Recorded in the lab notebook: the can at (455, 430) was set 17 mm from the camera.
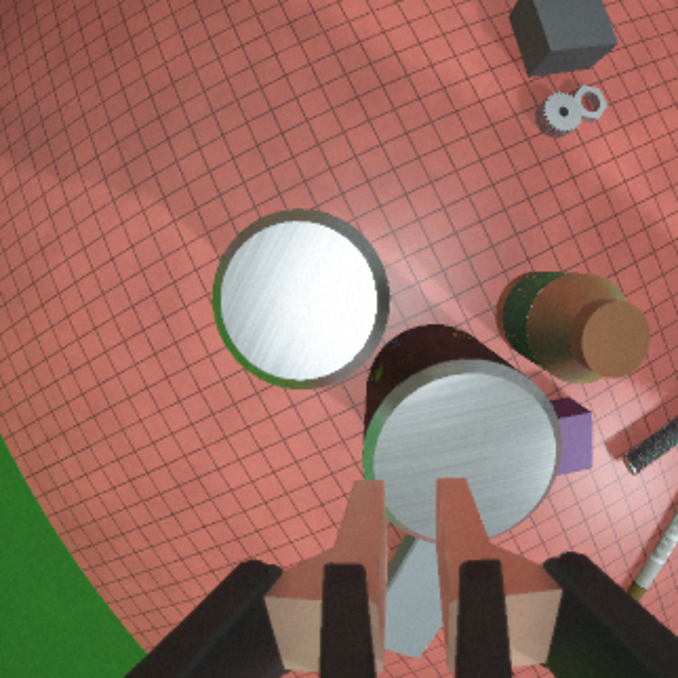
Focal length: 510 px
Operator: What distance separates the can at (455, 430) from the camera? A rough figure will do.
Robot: About 17 centimetres, going by the photo. Is 17 mm a typo?
